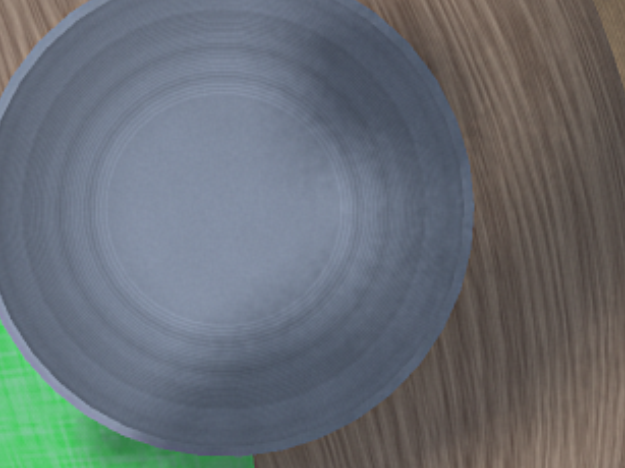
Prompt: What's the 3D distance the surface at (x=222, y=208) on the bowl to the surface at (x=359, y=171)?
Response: Somewhere around 0.041 m.

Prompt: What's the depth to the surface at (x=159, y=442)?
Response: Approximately 0.108 m.

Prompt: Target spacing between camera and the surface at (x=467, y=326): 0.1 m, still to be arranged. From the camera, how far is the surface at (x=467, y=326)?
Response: Close to 0.157 m.

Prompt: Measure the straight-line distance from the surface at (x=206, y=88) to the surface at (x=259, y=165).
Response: Around 0.027 m, point to point.

